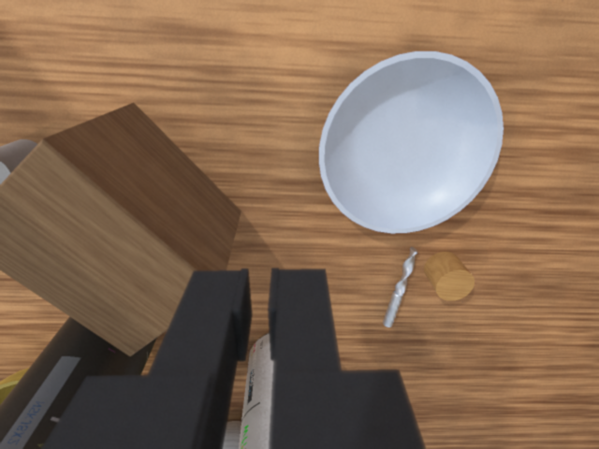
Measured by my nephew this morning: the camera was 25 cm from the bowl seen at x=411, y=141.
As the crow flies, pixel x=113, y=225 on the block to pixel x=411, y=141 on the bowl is 19.7 cm.
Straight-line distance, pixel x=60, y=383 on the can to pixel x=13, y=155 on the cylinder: 14.3 cm.
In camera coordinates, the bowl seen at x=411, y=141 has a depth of 25 cm.
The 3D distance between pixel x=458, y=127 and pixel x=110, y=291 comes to 24 cm.
